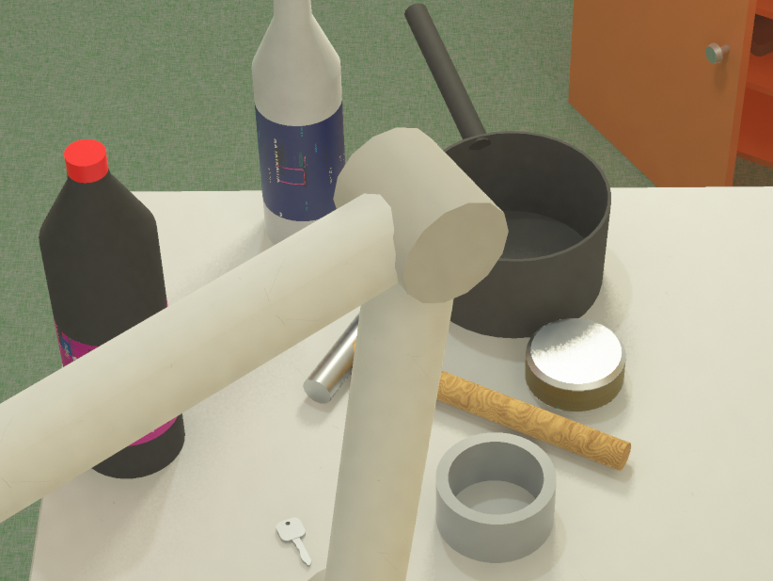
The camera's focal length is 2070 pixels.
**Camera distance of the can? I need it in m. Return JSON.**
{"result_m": 1.75}

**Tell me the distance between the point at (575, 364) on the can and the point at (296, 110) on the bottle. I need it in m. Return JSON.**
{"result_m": 0.32}

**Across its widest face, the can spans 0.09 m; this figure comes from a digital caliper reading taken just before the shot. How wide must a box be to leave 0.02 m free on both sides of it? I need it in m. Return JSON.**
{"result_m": 0.13}

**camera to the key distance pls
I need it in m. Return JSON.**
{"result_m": 1.79}

